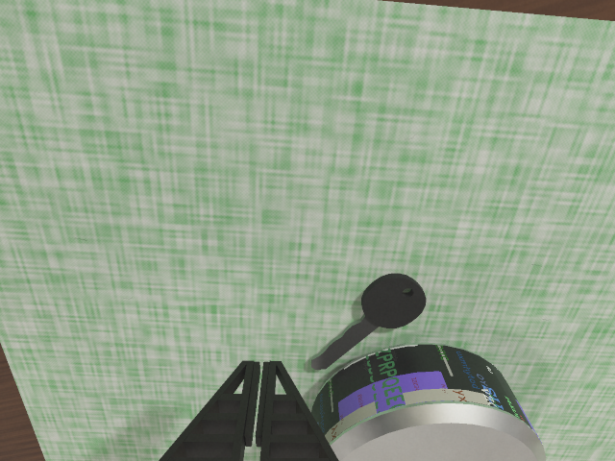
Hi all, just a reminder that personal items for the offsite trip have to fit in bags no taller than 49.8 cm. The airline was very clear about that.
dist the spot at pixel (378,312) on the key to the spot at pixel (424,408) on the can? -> 3.4 cm
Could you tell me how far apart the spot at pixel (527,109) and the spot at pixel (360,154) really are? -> 4.9 cm
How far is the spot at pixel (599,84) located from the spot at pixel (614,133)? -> 1.7 cm
